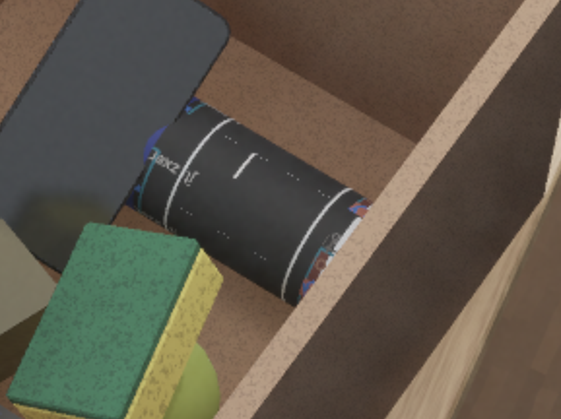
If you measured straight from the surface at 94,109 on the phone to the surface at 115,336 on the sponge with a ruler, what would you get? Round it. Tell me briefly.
Around 7 in, point to point.
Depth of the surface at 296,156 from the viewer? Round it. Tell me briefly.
Looks like 52 in.
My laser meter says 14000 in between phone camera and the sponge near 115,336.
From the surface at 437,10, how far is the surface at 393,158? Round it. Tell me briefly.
~5 in
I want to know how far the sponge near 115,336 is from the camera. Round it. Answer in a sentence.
That 14000 in doesn't fit this picture. I'd estimate 44 in.
